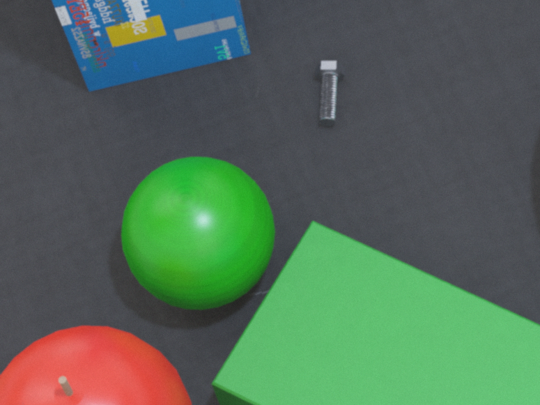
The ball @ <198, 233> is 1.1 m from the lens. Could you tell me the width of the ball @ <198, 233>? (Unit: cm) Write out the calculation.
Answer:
Depth = 110.0 cm (your figure)
Opposite edges: (126, 260), (268, 205)
Size in pixels = sqrt((268 - 126)^2 + (260 - 205)^2) = 152 px
Focal length: about 2490 px
Real size = depth * size in pixels / focal length = 110.0 * 152 / 2490 = 6.7 cm
